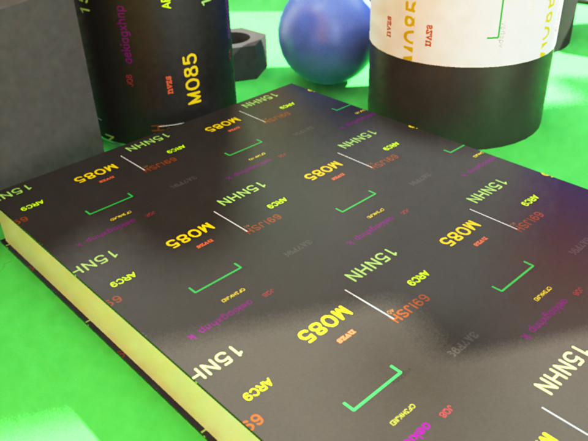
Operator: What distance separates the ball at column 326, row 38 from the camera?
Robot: 35.1 centimeters
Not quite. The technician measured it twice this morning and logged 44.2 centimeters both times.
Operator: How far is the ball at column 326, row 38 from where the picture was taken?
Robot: 44.2 centimeters
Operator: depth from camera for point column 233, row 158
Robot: 33.5 centimeters
